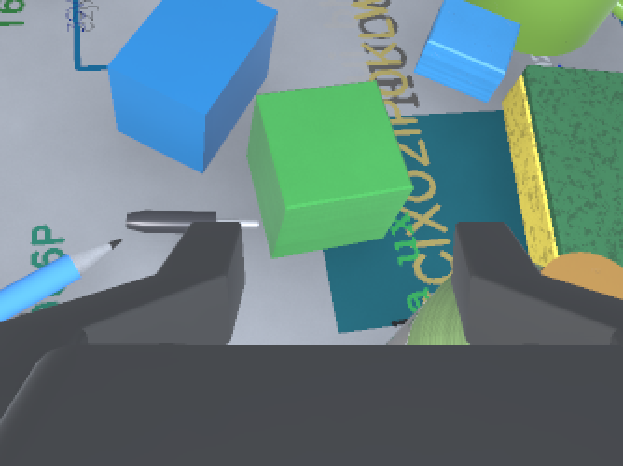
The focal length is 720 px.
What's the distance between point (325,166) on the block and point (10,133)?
About 141 mm
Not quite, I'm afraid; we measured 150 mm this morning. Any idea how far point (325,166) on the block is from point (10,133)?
150 mm
